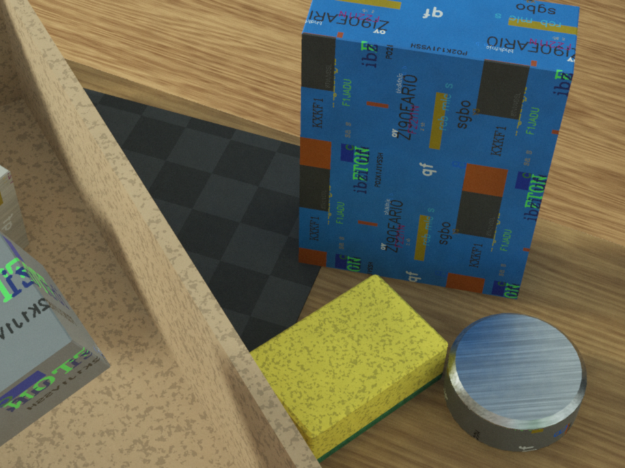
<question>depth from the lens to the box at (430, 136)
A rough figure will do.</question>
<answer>Depth: 71 cm.</answer>
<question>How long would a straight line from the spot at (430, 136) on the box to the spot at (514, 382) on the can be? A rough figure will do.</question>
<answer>Roughly 16 cm in a straight line.</answer>
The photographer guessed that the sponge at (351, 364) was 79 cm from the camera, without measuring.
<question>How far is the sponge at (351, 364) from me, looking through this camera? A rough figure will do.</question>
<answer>It's 73 cm away.</answer>
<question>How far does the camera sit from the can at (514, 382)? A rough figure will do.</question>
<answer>Maybe 73 cm.</answer>
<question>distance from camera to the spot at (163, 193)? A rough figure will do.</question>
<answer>It's about 86 cm away.</answer>
